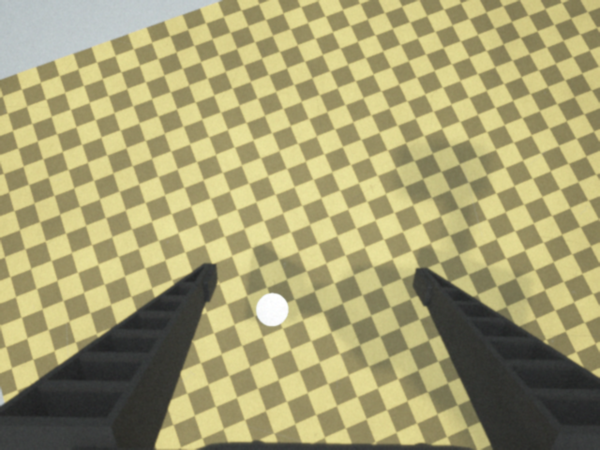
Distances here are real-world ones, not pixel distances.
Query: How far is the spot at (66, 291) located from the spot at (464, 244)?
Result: 25 centimetres.
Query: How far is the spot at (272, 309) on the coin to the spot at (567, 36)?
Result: 27.4 centimetres.
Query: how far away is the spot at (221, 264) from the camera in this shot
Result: 20.4 centimetres.
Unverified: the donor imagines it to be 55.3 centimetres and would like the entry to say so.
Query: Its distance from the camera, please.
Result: 20.4 centimetres.
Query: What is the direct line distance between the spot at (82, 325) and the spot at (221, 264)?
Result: 9.1 centimetres.
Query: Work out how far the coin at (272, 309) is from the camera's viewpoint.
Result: 19.9 centimetres.
